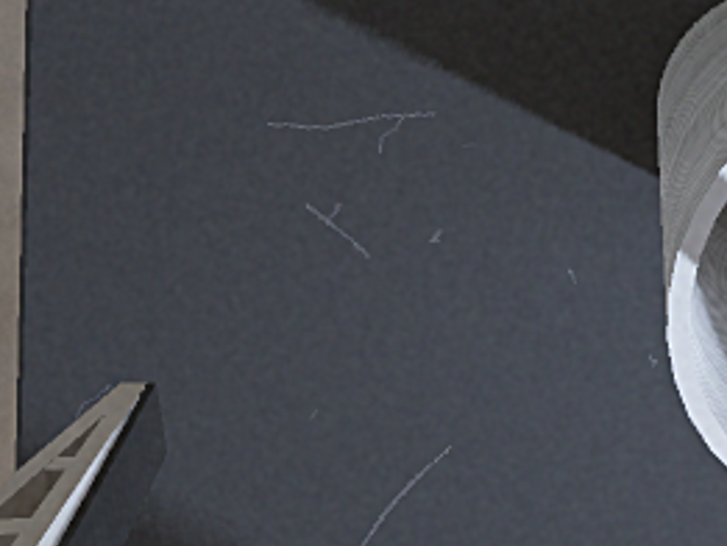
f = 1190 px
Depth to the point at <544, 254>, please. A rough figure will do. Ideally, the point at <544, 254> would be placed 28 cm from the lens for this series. 26 cm
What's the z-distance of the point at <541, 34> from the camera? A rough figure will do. 24 cm
